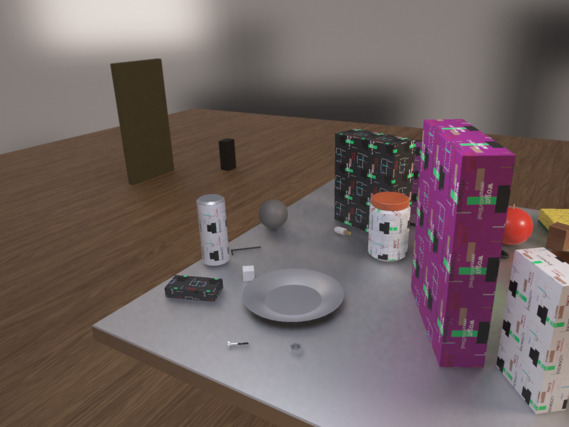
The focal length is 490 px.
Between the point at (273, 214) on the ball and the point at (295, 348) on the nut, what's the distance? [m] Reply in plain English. Taking depth into account, the point at (273, 214) on the ball and the point at (295, 348) on the nut are 0.418 m apart.
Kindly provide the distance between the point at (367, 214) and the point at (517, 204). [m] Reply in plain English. Measured point to point, the point at (367, 214) and the point at (517, 204) are 2.515 m apart.
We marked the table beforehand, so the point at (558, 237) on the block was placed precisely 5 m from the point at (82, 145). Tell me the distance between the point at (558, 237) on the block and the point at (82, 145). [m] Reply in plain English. Measured point to point, the point at (558, 237) on the block and the point at (82, 145) are 5 m apart.
